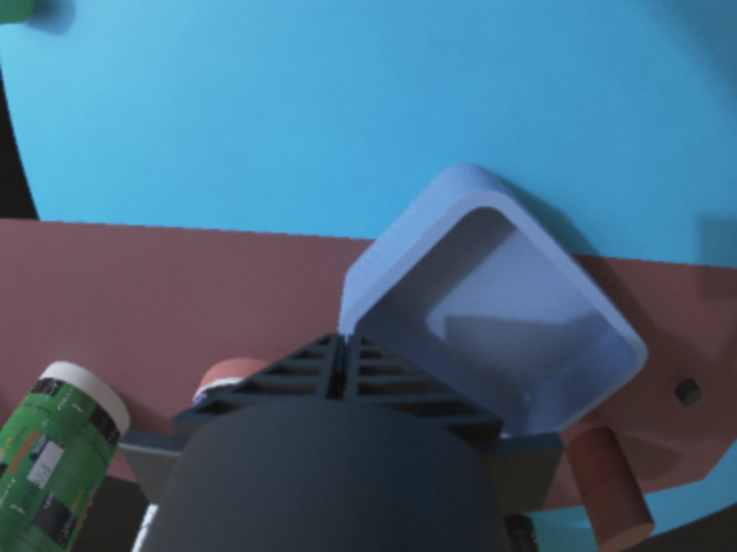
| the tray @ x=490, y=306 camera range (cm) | 18 |
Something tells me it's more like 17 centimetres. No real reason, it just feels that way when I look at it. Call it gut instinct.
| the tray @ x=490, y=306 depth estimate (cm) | 18 |
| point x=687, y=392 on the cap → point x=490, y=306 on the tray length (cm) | 16 |
